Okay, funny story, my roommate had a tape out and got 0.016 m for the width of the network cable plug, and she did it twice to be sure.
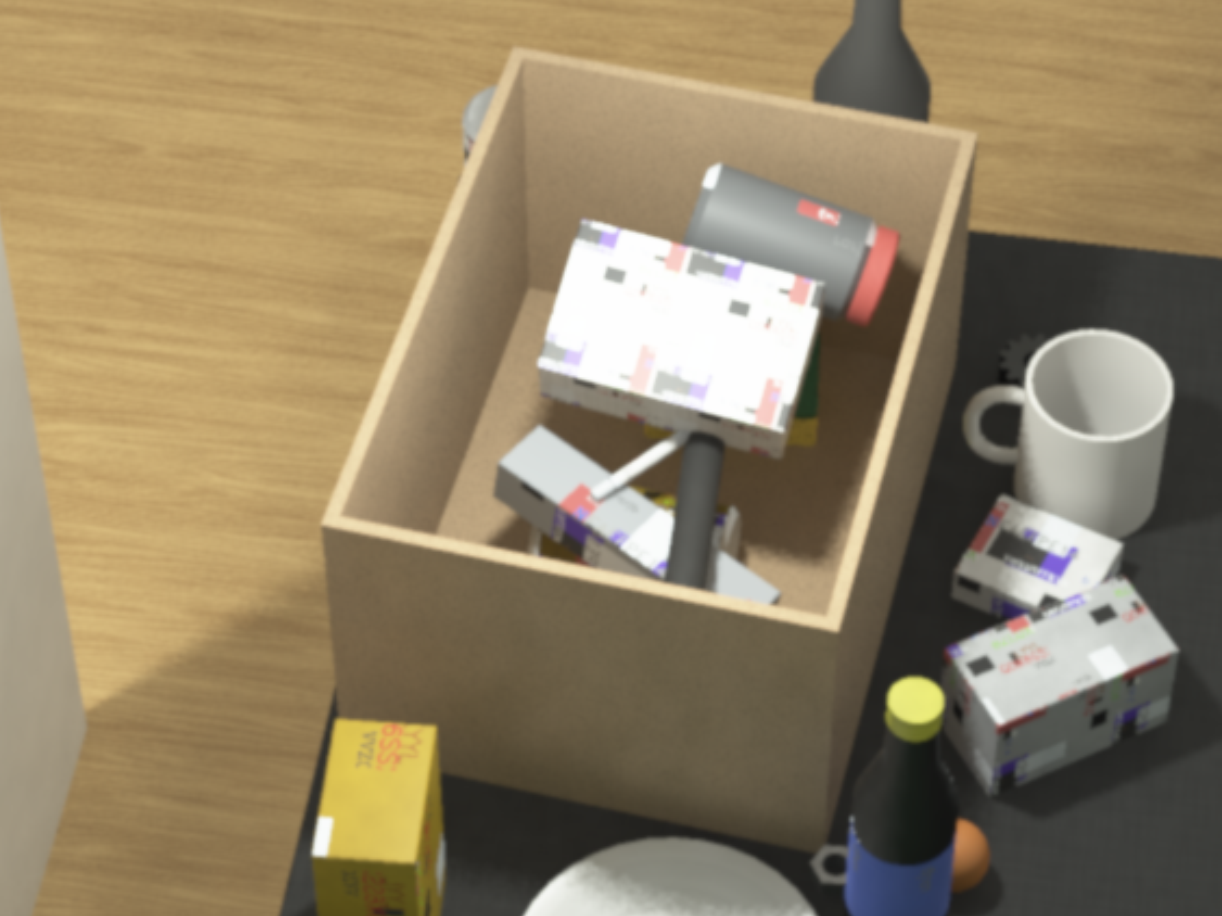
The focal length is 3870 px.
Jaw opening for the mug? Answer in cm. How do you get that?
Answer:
Distance from the camera ~ 242.8 cm
Edge pixels: (994, 387), (1161, 455)
Apparent span = sqrt((1161 - 994)**2 + (455 - 387)**2) = 180 px
Real span = distance from the camera * apparent span / focal length = 242.8 * 180 / 3870 = 11.3 cm
